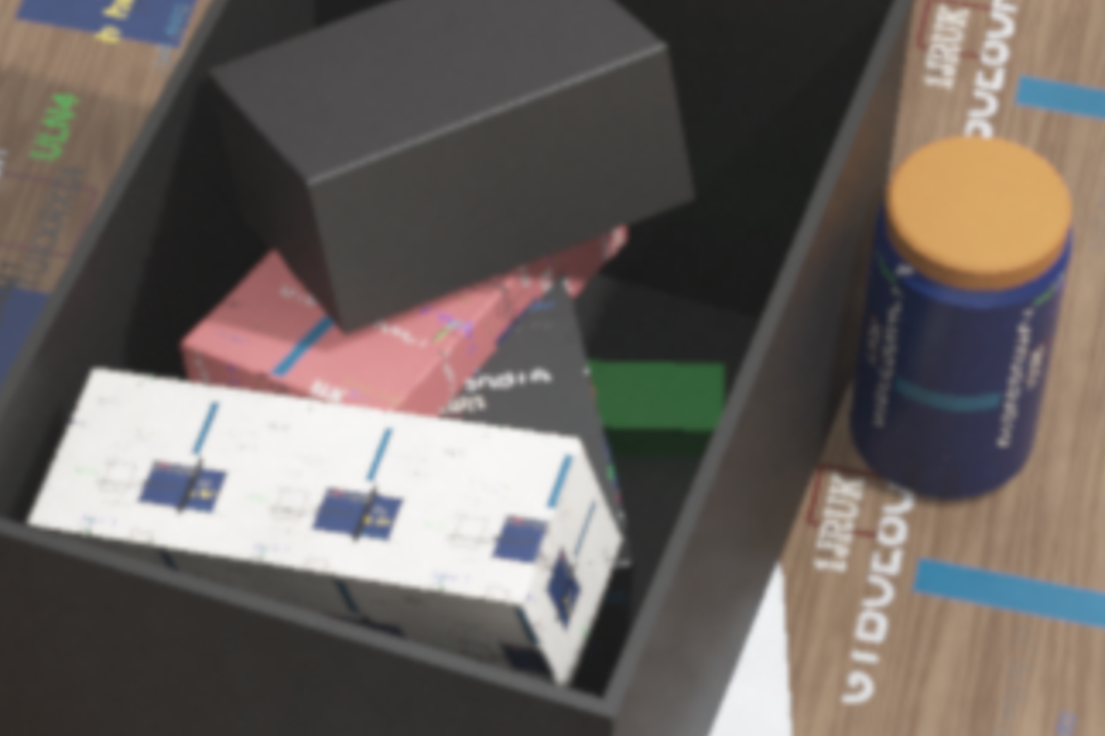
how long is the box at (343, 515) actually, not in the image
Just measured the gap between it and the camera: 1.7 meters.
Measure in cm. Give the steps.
Depth = 170.0 cm (from the question)
Opposite edges: (76, 416), (604, 574)
Span in pixels = sqrt((604 - 76)^2 + (574 - 416)^2) = 551 px
Focal length: about 4510 px
Real span = depth * span in pixels / focal length = 170.0 * 551 / 4510 = 20.8 cm
